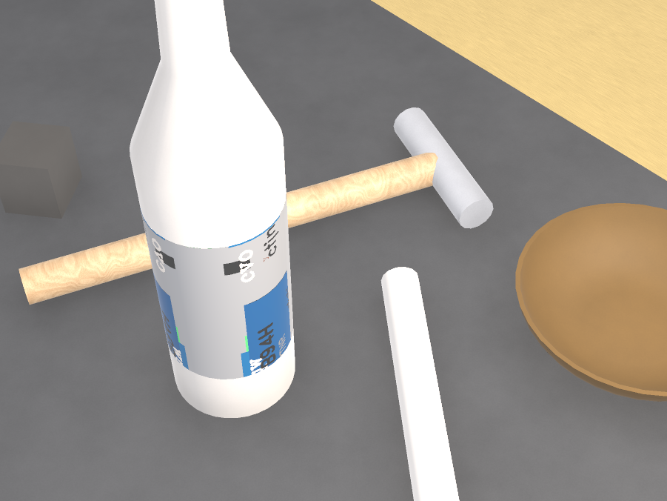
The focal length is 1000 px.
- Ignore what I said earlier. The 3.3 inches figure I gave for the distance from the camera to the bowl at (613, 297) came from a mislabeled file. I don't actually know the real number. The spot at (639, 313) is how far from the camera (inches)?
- About 25.9 inches.
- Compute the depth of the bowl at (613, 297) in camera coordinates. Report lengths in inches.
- About 26.2 inches.
